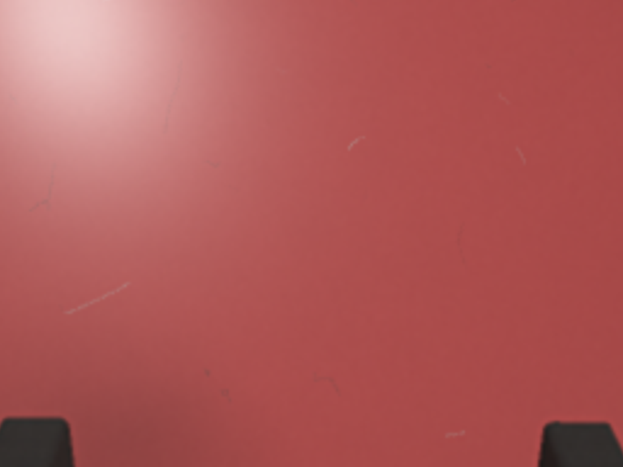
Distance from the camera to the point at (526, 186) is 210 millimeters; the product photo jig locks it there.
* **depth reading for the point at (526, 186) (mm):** 210
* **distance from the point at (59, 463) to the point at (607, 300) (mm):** 125
